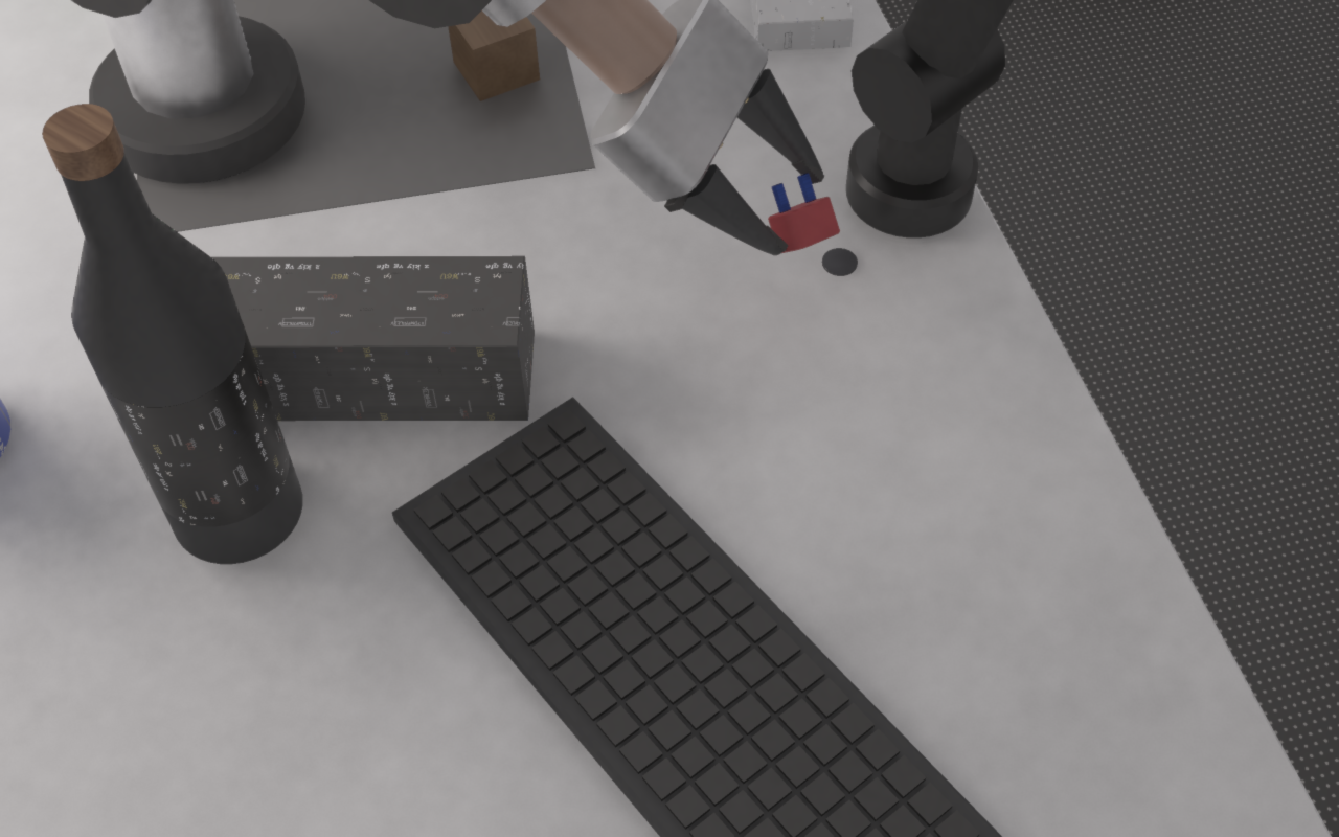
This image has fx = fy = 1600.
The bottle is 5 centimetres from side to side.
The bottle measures 5 centimetres across.
